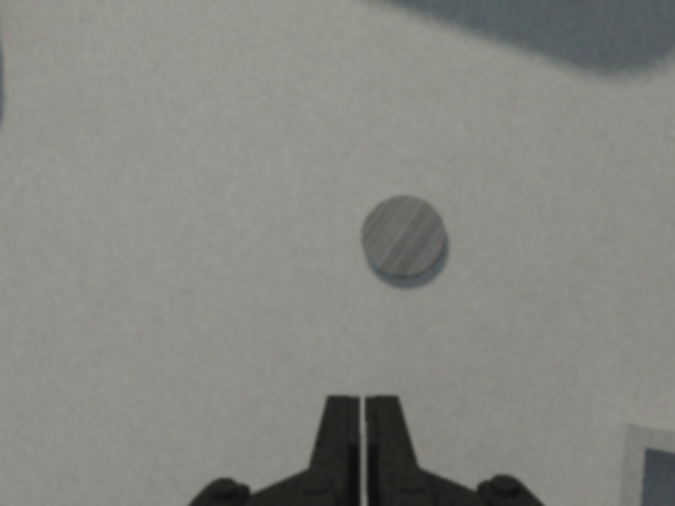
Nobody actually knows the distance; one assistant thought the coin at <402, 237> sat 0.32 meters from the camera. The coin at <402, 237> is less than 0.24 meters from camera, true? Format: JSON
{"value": true}
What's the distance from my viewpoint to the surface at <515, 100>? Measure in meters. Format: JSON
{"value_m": 0.19}
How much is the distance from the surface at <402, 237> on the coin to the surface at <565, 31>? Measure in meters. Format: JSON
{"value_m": 0.08}
